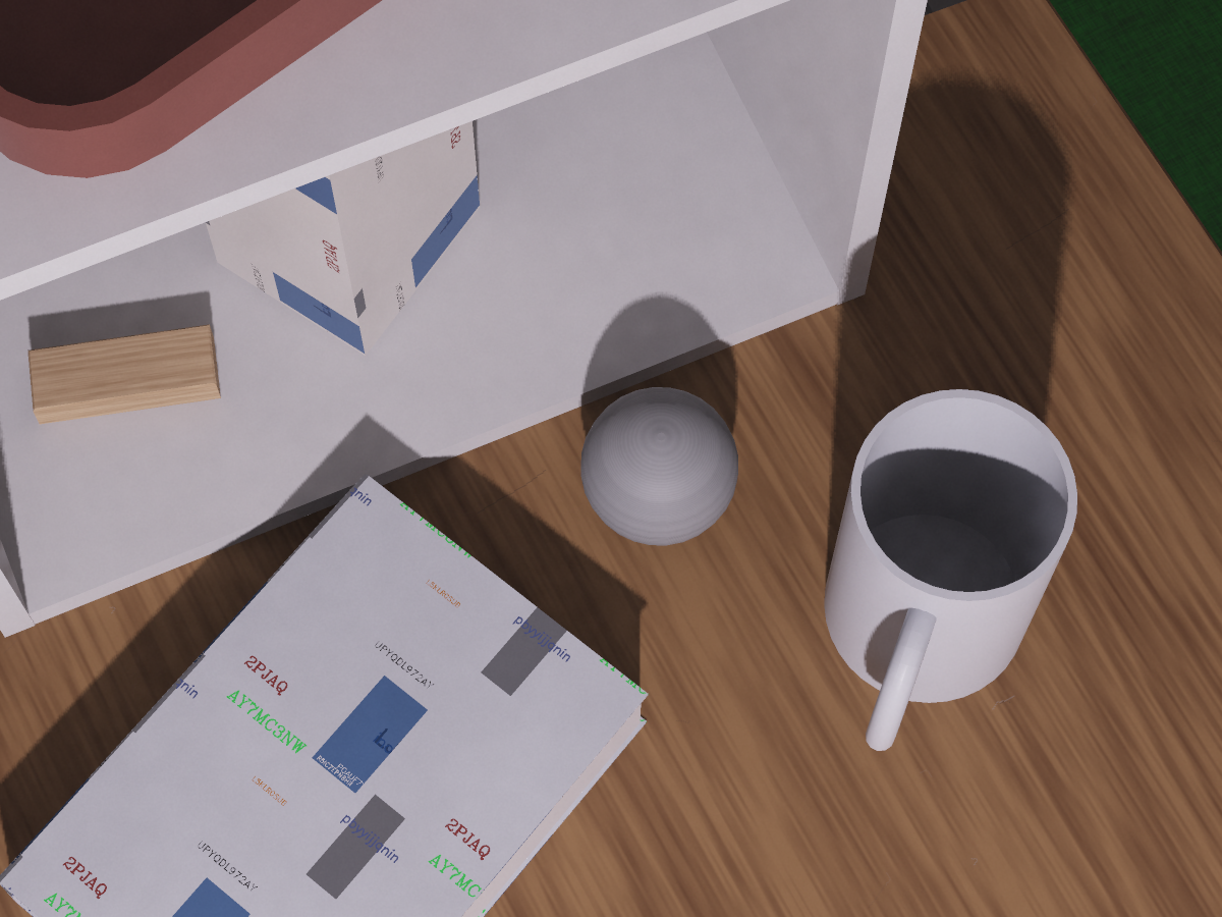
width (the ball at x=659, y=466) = 6 centimetres
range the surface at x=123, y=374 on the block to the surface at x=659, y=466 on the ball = 20 centimetres
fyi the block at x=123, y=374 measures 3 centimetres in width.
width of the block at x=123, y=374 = 3 centimetres
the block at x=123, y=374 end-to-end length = 7 centimetres
